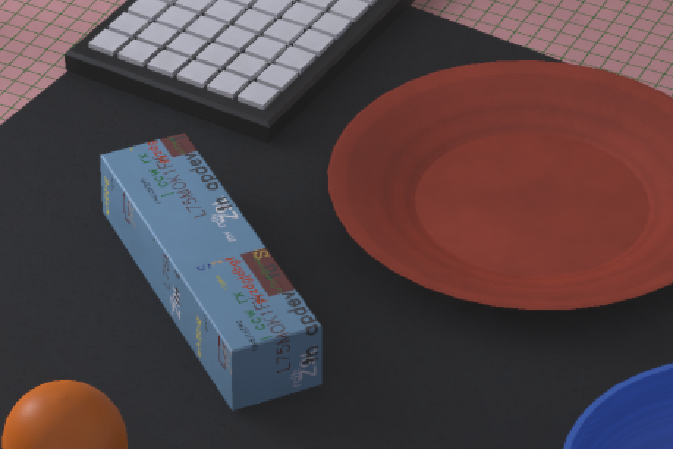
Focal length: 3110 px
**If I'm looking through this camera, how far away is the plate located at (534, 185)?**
1.6 m

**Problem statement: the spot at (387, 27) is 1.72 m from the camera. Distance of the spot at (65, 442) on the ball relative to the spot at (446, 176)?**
0.31 m

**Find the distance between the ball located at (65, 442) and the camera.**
1.38 m

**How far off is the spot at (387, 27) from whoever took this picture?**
1.72 m

